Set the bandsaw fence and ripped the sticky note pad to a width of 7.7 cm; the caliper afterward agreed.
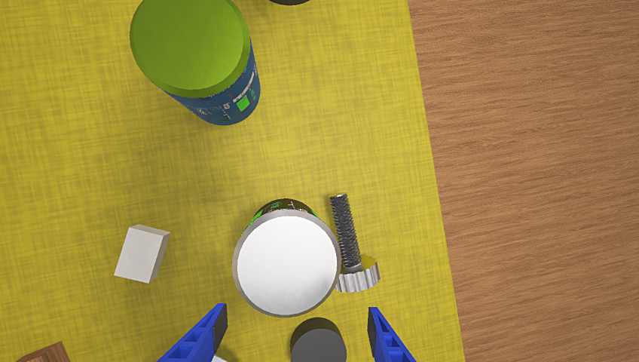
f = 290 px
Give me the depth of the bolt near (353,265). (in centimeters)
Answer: 27.8 cm.
